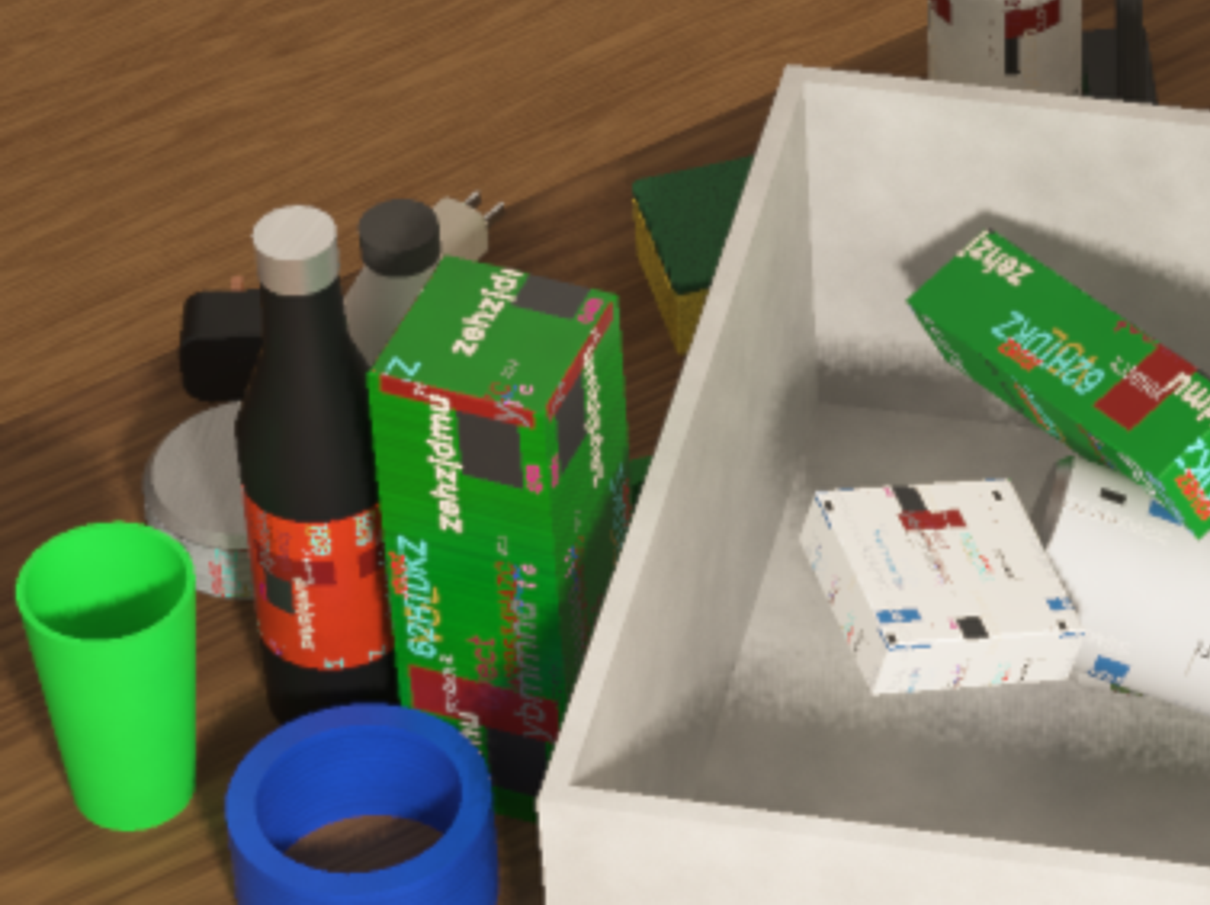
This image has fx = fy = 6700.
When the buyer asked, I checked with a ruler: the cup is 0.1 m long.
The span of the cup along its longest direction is 0.1 m.
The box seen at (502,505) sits 2.1 m from the camera.
